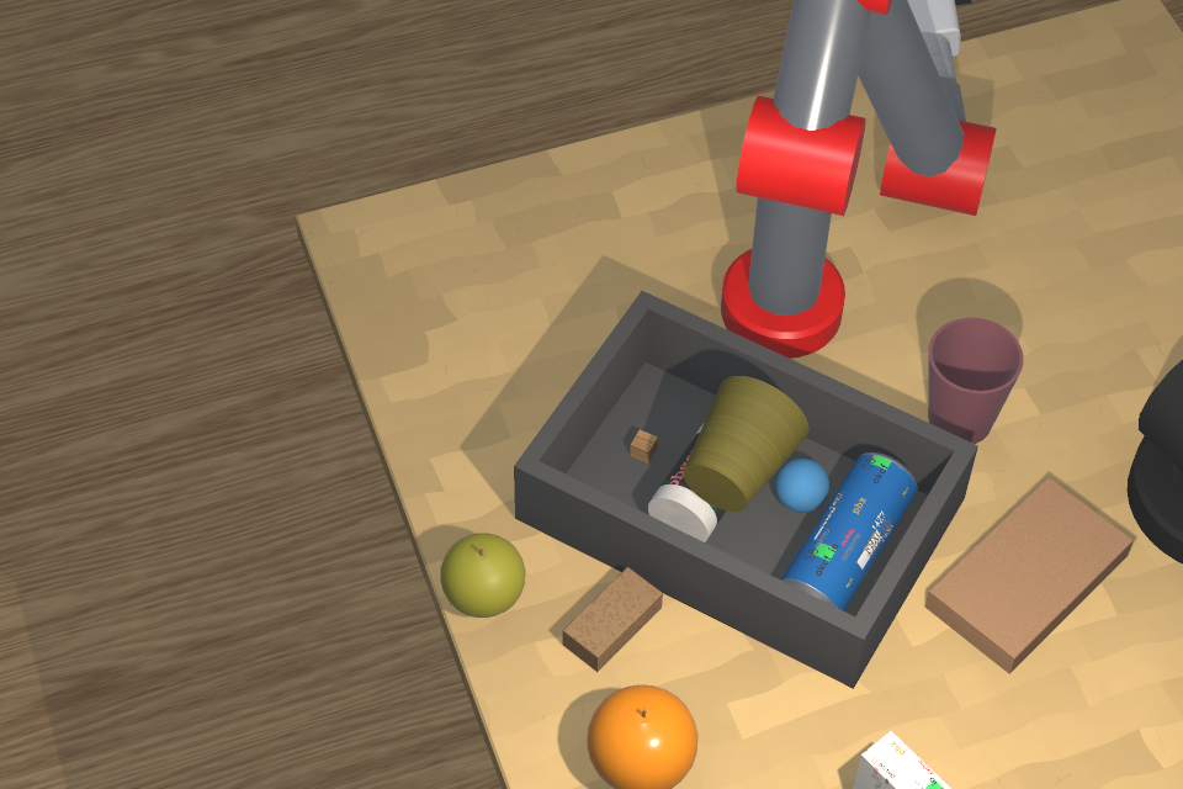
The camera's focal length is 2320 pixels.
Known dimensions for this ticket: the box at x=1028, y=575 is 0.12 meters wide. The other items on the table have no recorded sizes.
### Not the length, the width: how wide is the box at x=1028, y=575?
0.12 meters

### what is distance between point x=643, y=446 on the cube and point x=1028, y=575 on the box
0.43 meters

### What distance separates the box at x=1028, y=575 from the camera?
2.44 meters

